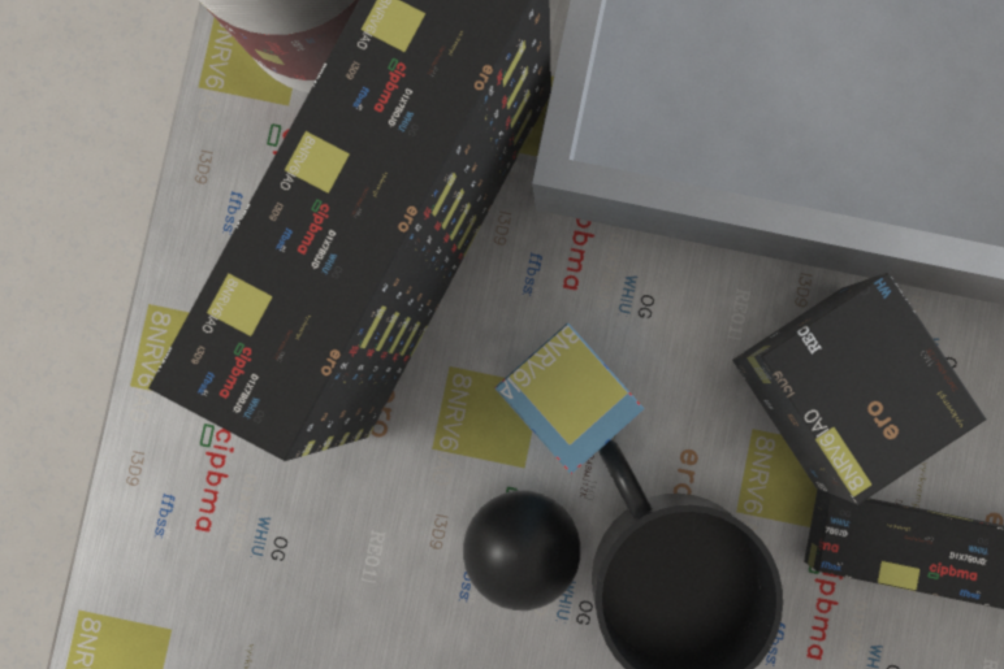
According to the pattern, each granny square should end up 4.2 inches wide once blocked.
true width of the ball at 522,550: 2.2 inches
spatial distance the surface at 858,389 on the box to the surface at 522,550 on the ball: 7 inches
